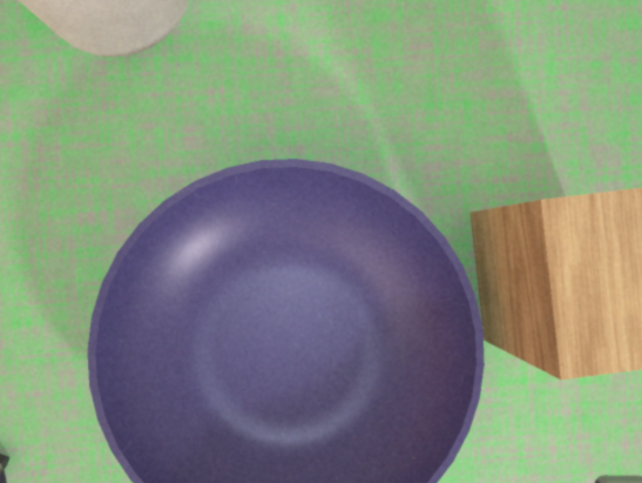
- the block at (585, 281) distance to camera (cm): 16.3
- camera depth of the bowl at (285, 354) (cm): 21.9
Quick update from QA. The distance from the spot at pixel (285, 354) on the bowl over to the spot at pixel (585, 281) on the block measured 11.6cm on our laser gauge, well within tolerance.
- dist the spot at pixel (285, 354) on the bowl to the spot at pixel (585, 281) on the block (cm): 11.6
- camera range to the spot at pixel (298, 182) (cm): 20.1
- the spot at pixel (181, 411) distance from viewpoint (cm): 21.1
